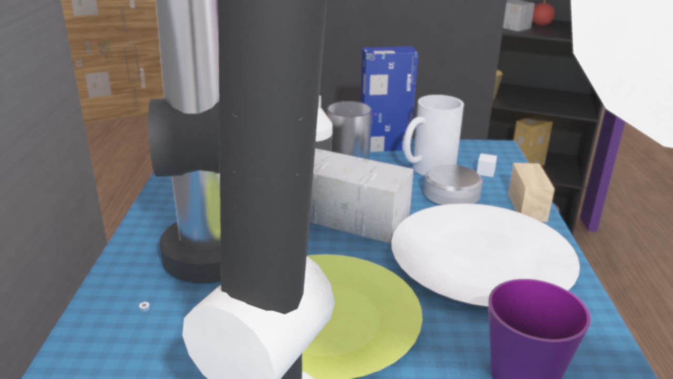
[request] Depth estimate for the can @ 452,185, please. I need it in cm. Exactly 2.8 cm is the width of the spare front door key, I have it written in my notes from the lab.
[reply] About 88.7cm
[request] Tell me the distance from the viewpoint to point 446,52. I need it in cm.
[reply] About 130.3cm
